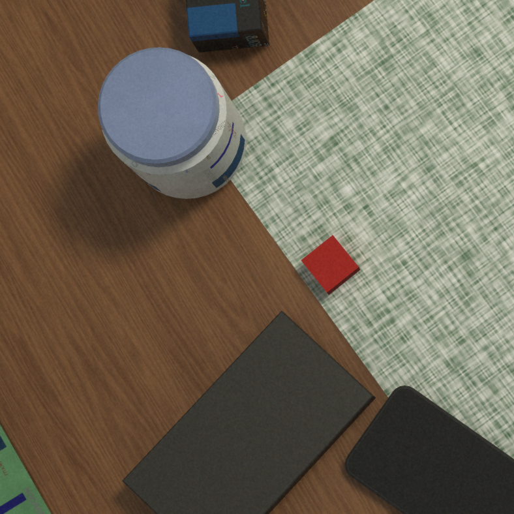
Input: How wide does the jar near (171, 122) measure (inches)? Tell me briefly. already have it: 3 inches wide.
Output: 3 inches wide.
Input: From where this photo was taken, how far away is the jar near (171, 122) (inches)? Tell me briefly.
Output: 35.4 inches.
